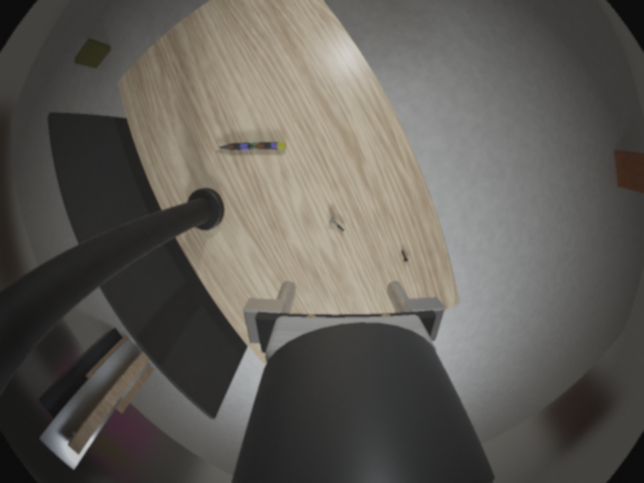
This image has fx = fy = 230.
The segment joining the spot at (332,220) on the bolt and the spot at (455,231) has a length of 101.6 centimetres.
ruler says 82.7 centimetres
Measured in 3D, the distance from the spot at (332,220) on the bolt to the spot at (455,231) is 82.7 centimetres.
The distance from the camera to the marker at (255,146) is 32.3 centimetres.
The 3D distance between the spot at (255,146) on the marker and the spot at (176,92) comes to 21 centimetres.
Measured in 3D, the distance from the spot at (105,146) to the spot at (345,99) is 57.2 centimetres.
